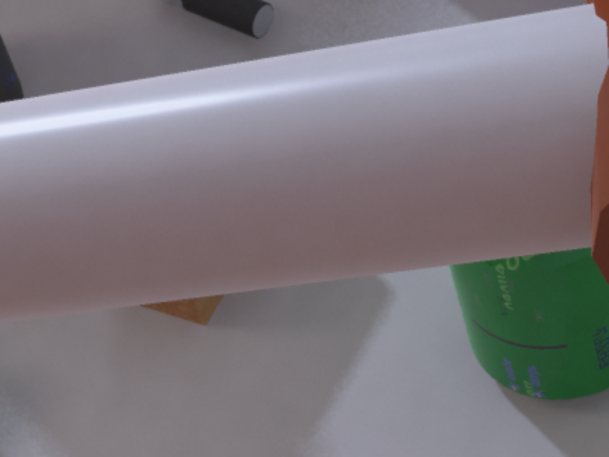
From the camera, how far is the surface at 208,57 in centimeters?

That's 122.2 cm.

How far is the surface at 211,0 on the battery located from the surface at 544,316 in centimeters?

Straight line: 23.7 cm.

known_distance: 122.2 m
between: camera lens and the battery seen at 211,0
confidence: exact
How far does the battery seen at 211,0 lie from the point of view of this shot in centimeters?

Roughly 122.2 cm. The 122.2 m figure must have the wrong number or unit.

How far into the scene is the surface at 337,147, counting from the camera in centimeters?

It's about 73.6 cm away.

